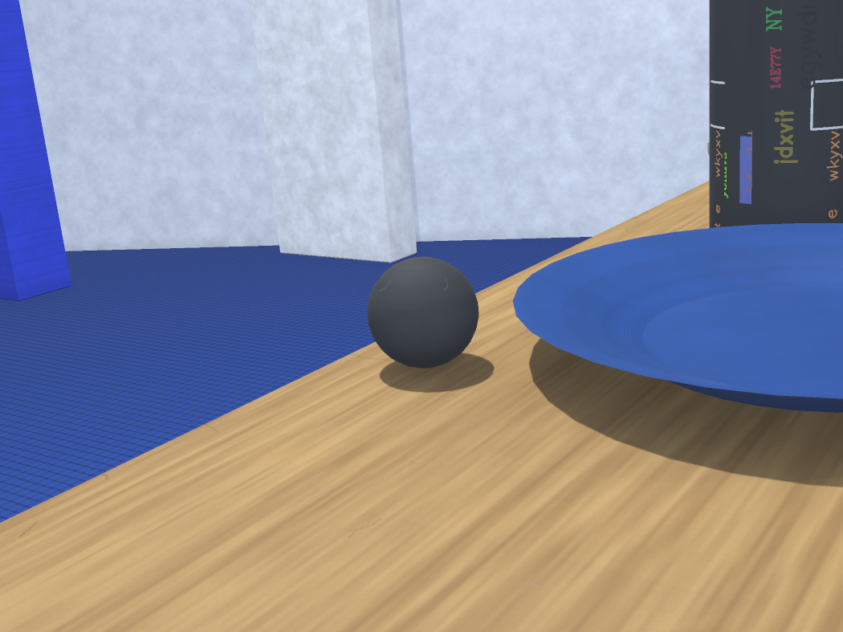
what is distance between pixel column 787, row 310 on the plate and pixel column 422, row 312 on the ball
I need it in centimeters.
about 14.7 centimeters
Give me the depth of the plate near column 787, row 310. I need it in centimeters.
about 39.7 centimeters
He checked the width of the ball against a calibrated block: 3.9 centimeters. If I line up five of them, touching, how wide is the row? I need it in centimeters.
19.5 centimeters
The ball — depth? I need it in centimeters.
about 35.4 centimeters
